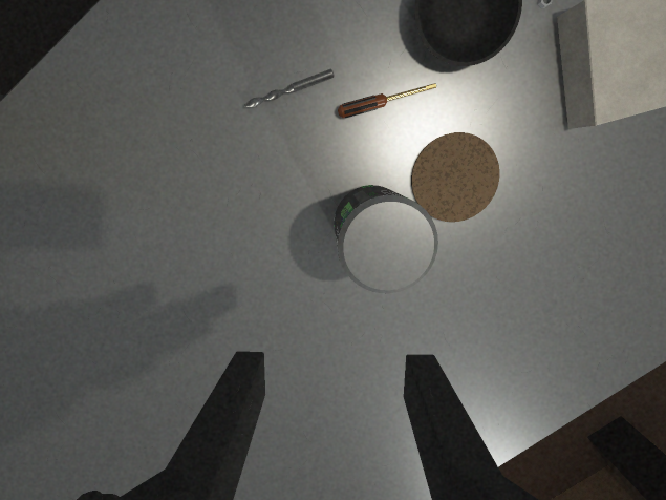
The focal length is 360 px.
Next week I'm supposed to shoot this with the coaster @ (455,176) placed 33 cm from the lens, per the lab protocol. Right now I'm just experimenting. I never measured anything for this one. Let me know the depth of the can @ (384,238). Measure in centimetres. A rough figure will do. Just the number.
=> 26
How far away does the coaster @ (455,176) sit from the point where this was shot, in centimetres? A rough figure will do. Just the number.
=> 36
